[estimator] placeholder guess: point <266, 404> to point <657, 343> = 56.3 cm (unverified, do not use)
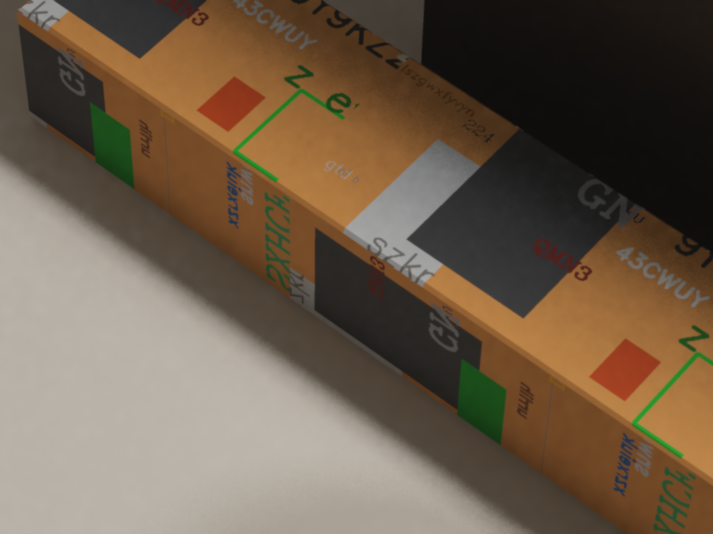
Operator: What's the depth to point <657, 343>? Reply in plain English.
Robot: The camera sees point <657, 343> at a depth of 54.8 cm.
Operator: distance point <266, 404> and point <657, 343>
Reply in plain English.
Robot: A straight line from point <266, 404> to point <657, 343> would be 8.4 cm long.
